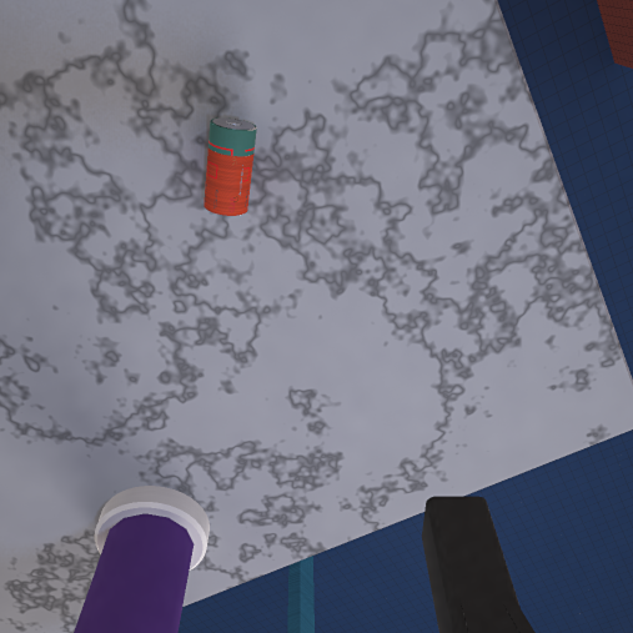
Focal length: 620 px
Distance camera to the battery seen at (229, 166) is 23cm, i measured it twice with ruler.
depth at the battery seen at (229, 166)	23cm
